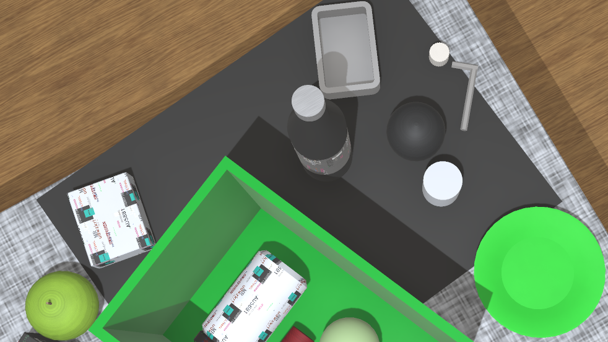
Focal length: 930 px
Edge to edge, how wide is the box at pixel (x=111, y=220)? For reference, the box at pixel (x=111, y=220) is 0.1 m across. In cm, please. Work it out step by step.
Physical size ≈ 10.0 cm (as stated)
No estimate is needed, so the answer is 10.0 cm.
